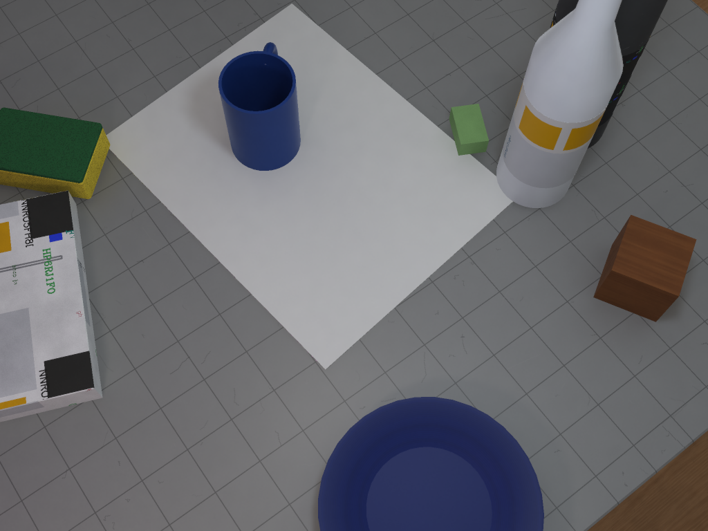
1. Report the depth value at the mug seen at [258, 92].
34.6 inches
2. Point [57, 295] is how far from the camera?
31.2 inches
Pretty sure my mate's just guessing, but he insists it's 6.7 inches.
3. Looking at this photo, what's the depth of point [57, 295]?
31.2 inches
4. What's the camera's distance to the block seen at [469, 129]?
34.8 inches
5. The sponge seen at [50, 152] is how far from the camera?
33.3 inches
